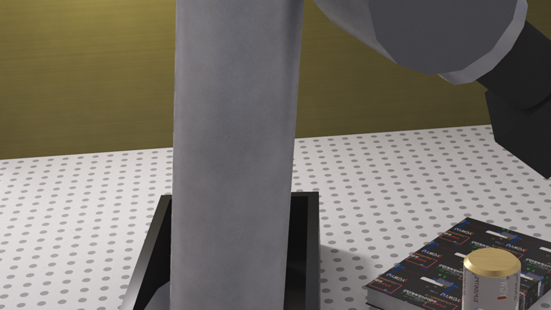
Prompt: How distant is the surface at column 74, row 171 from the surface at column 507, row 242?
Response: 27 inches

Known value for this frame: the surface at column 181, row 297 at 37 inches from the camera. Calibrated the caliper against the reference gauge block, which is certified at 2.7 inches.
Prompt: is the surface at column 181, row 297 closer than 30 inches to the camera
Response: no

